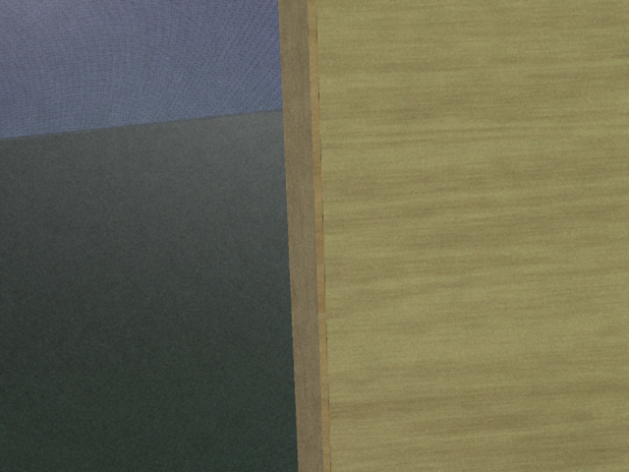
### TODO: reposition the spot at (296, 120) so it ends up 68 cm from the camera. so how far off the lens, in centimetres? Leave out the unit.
56.5

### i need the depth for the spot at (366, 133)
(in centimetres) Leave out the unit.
47

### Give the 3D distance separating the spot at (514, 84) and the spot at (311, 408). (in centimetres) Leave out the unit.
24.3

